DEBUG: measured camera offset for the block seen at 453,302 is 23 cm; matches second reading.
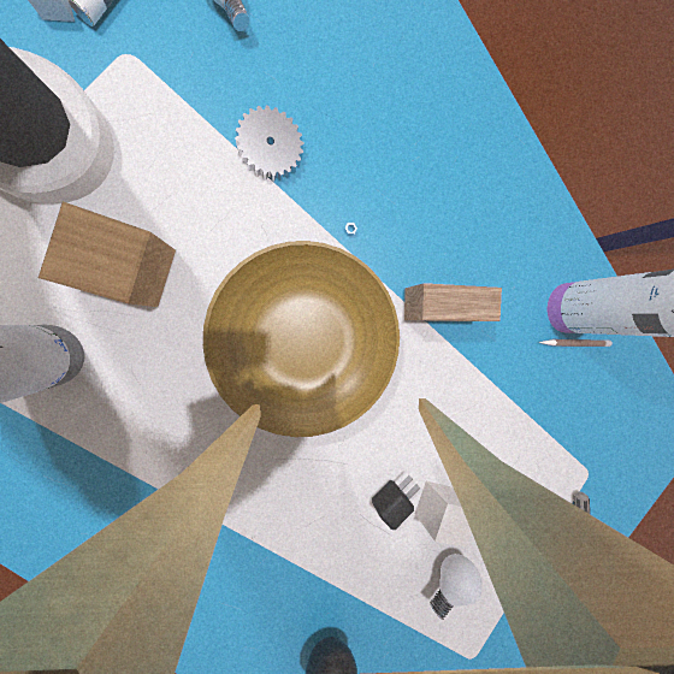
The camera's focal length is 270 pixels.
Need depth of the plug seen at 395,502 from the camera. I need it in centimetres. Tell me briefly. The depth is 24 cm.
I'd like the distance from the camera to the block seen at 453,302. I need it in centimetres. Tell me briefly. 23 cm.
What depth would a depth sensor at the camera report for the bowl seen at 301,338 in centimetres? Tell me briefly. The depth is 23.4 cm.
